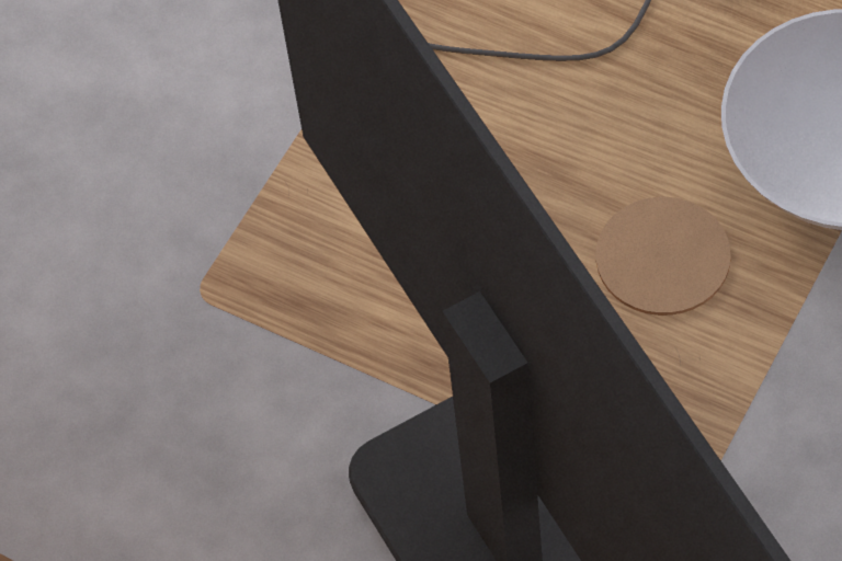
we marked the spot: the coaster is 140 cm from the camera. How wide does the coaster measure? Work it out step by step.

Distance = 140.0 cm (given)
Edges: (596, 256), (729, 256)
Apparent size = 729 - 596 = 133 px
Focal length ≈ 2870 px
Actual size = distance * apparent size / focal length = 140.0 * 133 / 2870 = 6.5 cm
